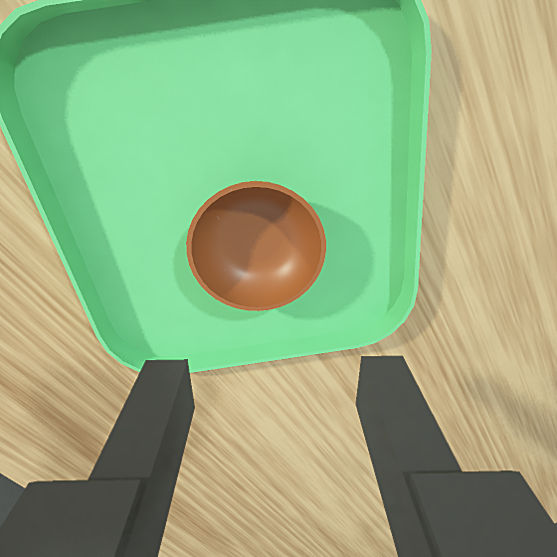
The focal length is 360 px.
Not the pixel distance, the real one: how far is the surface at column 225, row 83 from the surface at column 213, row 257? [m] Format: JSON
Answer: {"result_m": 0.102}
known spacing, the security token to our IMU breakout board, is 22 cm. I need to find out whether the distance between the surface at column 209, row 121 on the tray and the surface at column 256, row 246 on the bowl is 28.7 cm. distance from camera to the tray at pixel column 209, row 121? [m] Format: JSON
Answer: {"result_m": 0.207}
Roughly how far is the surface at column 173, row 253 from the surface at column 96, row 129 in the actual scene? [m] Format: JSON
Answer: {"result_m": 0.085}
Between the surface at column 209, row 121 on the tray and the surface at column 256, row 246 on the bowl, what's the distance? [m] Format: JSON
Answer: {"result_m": 0.081}
